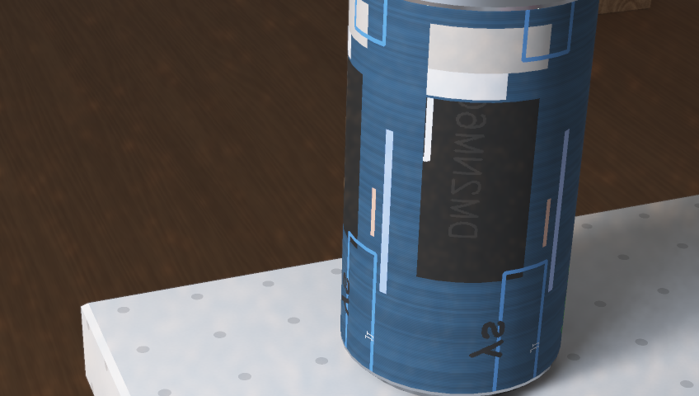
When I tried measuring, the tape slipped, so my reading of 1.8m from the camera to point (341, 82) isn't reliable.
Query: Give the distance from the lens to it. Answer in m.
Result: 2.651m.
